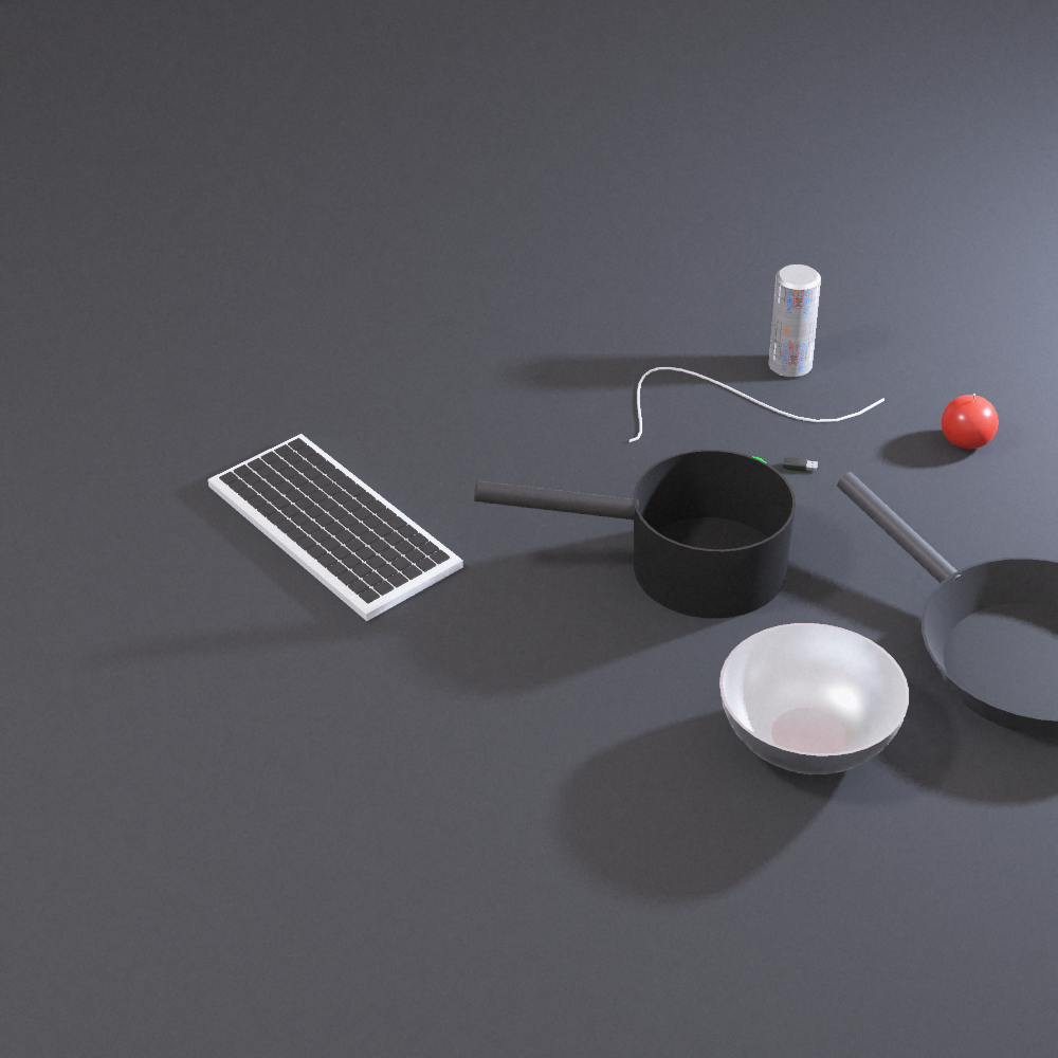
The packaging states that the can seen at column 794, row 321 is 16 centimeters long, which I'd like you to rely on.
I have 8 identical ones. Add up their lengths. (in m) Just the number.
1.28
